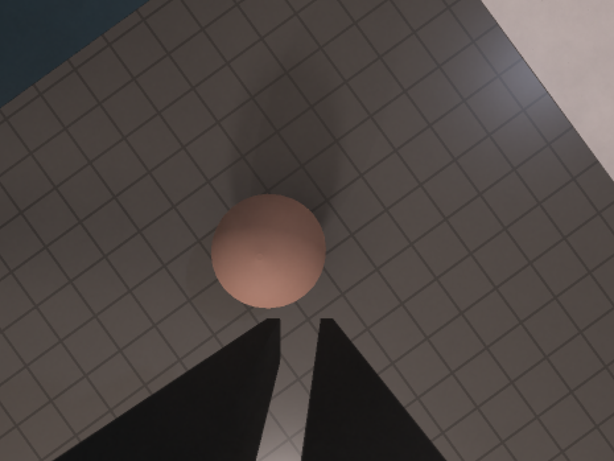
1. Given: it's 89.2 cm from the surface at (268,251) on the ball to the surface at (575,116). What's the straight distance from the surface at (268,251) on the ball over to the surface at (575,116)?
Using the given value, 89.2 cm.
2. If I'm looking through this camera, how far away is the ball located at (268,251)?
The camera is 18.4 cm from the ball located at (268,251).
